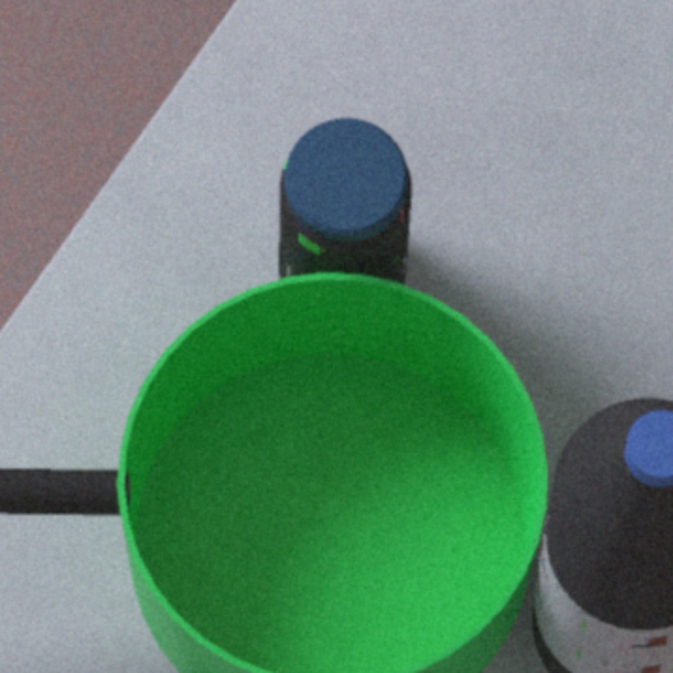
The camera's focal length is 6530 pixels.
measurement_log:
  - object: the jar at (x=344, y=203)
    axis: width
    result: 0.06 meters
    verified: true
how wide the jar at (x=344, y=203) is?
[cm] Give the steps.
Actual span ≈ 6.0 cm, as given
No estimate is needed, so the answer is 6.0 cm.
